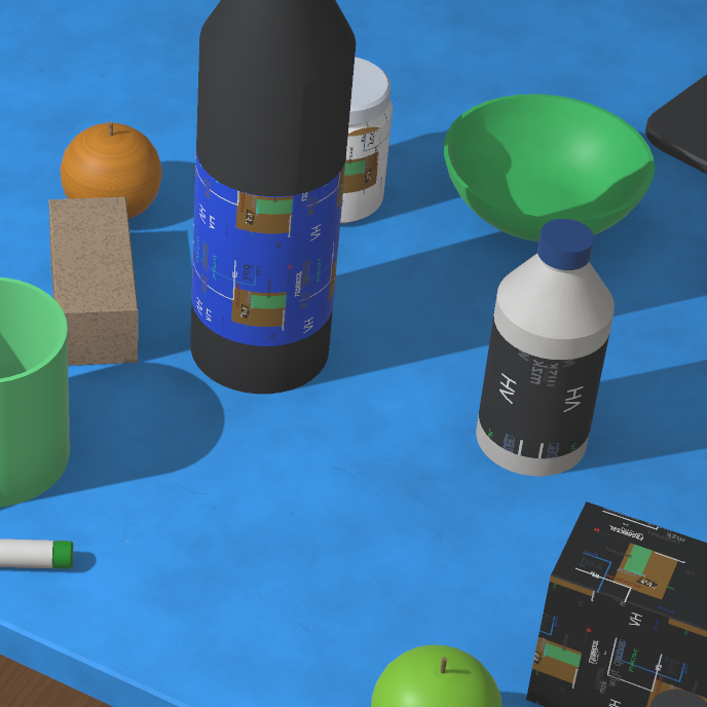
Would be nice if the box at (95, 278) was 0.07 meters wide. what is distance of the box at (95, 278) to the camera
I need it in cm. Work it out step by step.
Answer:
Real size ≈ 5.0 cm
Opposite edges: (53, 283), (134, 278)
Size in pixels = √((134 - 53)² + (283 - 278)²) = 81 px
Focal length ≈ 2180 px
Distance = focal length · real size / size in pixels = 2180 · 5.0 / 81 = 134.6 cm
